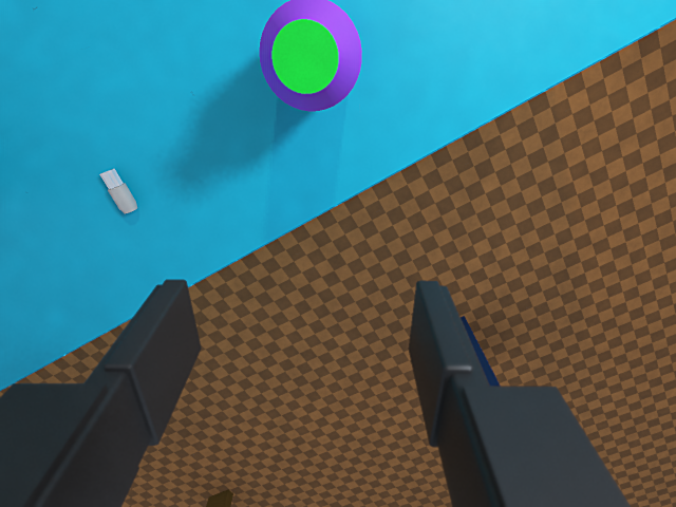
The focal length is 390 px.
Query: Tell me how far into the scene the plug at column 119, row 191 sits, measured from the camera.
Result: 35.7 cm
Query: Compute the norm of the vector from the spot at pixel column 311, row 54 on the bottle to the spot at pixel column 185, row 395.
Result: 183.8 cm
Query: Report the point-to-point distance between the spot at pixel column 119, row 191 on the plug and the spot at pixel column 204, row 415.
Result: 169.1 cm
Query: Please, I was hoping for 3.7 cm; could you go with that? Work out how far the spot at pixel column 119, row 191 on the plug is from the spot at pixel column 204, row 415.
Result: 169.1 cm
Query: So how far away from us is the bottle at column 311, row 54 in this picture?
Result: 17.5 cm
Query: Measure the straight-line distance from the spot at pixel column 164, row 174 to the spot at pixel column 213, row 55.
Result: 11.6 cm
